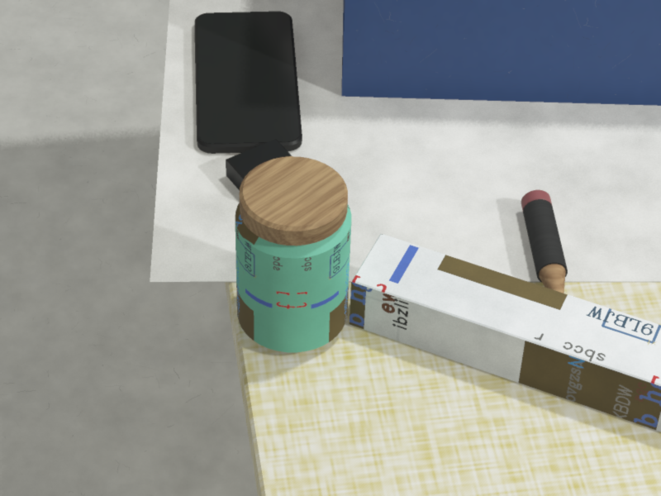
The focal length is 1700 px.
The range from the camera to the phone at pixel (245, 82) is 45.1 inches.
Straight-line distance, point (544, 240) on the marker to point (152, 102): 44.4 inches.
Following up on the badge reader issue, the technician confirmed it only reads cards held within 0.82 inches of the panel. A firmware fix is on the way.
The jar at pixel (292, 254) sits 36.4 inches from the camera.
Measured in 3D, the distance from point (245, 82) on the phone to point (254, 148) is 3 inches.
